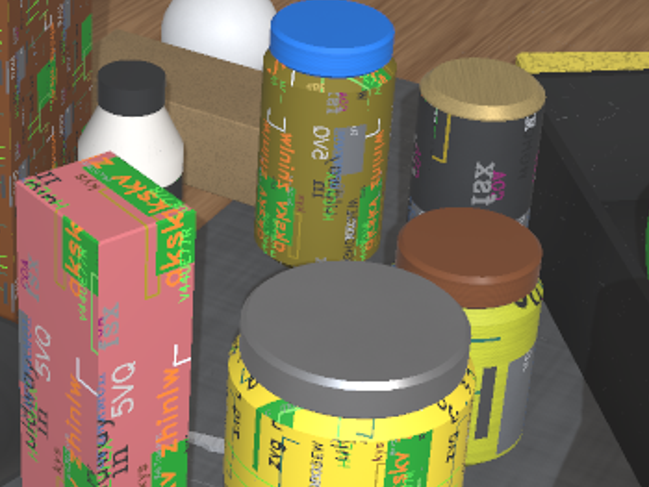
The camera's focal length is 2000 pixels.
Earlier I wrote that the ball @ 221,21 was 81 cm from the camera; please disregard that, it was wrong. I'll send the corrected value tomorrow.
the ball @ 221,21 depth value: 107 cm.
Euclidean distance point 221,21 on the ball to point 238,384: 43 cm.
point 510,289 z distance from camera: 79 cm.
